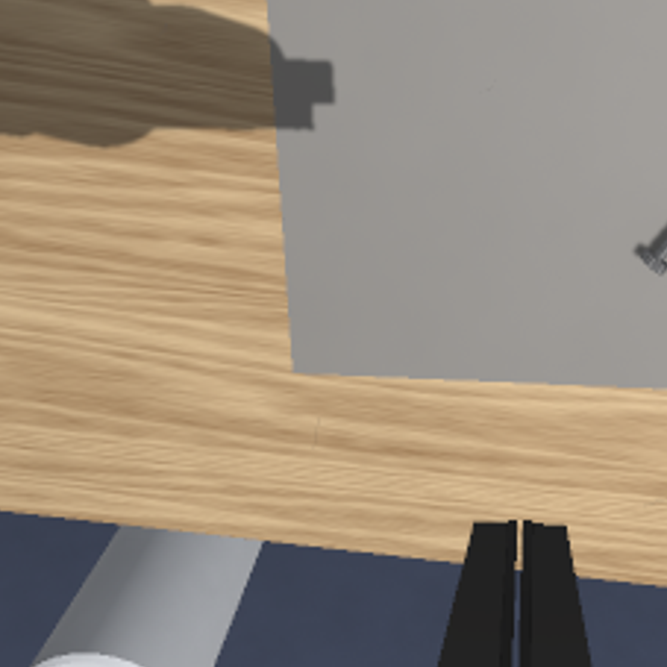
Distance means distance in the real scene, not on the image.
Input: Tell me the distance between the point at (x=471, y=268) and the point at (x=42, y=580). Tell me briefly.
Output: Estimated: 0.654 metres.
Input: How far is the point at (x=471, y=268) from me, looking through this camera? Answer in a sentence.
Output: That's 0.339 metres.
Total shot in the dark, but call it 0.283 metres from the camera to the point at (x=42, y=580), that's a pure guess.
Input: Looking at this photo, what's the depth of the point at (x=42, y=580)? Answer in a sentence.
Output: I'd estimate 0.849 metres.
